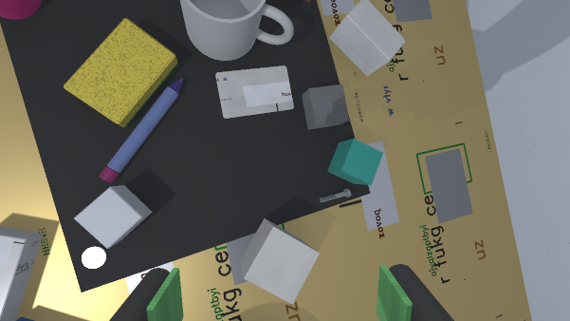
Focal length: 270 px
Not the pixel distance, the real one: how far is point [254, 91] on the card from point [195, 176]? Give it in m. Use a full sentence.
The Euclidean distance from point [254, 91] on the card to point [195, 176] measures 0.119 metres.

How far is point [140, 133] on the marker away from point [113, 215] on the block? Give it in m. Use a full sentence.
The 3D distance between point [140, 133] on the marker and point [113, 215] on the block comes to 0.085 metres.

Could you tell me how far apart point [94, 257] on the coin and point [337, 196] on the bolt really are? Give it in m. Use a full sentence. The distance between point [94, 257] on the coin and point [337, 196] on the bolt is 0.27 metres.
The vector from point [94, 257] on the coin to point [337, 196] on the bolt has a length of 0.27 metres.

